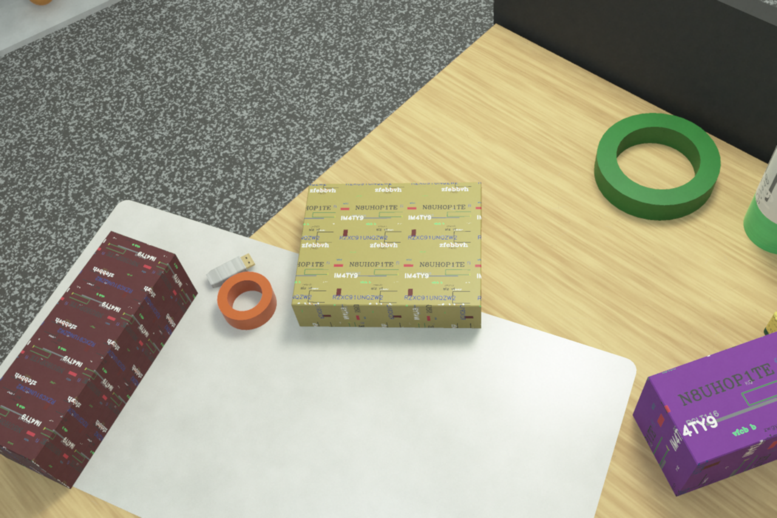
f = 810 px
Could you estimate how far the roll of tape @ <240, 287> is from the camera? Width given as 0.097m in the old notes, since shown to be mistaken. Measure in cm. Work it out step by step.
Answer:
Actual size: about 5.0 cm
Opposite edges: (221, 313), (272, 288)
Apparent size = sqrt((272 - 221)^2 + (313 - 288)^2) = 57 px
Distance = focal length * actual size / apparent size = 810 * 5.0 / 57 = 71.1 cm
